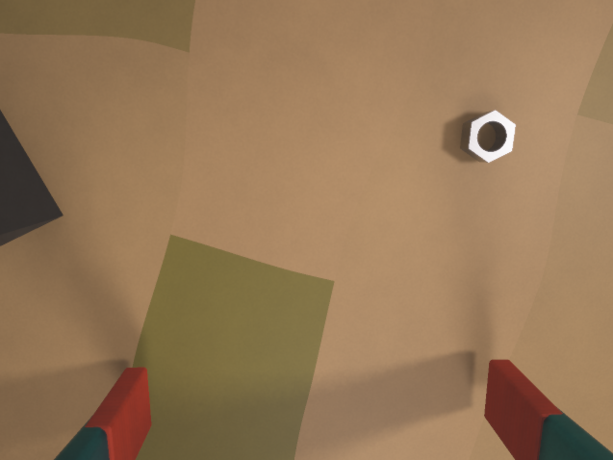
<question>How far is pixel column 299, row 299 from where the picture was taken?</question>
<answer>approximately 13.9cm</answer>
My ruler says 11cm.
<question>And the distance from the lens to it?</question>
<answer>11cm</answer>
